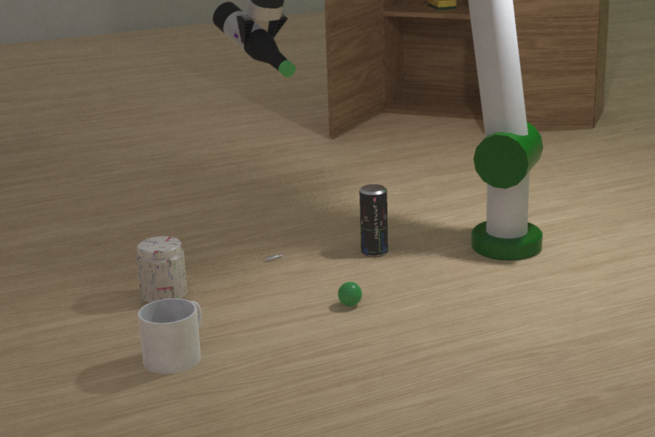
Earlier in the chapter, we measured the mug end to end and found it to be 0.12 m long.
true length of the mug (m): 0.12
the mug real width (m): 0.09
